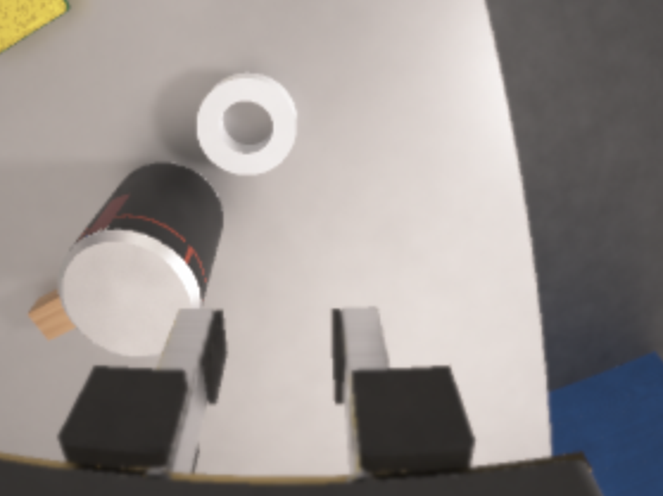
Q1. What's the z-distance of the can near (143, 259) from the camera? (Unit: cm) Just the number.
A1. 26.2

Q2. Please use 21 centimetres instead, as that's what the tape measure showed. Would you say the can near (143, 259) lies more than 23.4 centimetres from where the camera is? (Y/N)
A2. N

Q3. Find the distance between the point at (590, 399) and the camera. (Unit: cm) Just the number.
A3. 126.8

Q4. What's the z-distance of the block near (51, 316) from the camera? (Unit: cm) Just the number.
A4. 30.3

